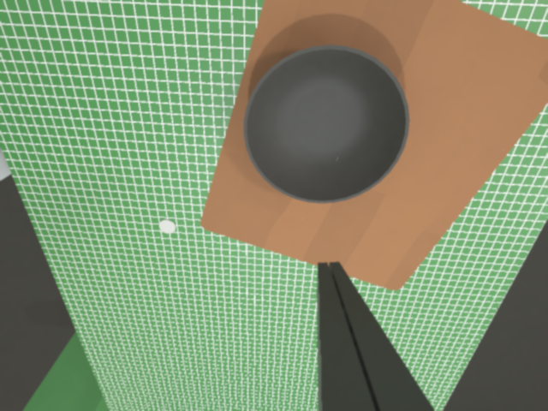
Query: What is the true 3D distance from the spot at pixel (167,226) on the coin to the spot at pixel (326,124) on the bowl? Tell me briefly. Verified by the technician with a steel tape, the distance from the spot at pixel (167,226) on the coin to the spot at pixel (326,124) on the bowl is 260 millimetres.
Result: It comes to 260 millimetres.
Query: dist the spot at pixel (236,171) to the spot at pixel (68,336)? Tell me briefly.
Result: It comes to 2573 millimetres.
